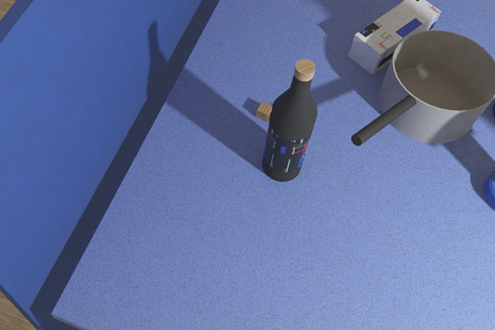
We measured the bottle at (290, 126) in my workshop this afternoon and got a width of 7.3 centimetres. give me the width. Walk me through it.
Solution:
Physical span = 7.3 cm (as stated)
No estimate is needed, so the answer is 7.3 cm.
